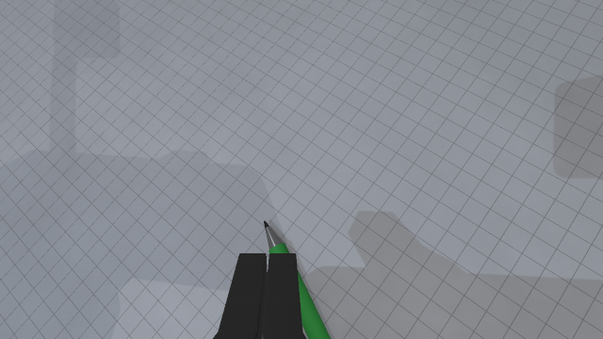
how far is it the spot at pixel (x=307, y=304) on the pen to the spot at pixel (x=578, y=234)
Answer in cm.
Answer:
15.3 cm
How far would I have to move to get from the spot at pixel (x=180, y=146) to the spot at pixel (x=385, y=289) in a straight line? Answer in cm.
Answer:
17 cm
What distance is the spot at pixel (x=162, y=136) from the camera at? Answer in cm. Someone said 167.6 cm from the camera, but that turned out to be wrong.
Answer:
26.5 cm
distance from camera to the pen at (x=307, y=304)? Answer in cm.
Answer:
19.6 cm
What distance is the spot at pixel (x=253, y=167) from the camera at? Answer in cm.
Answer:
24.3 cm
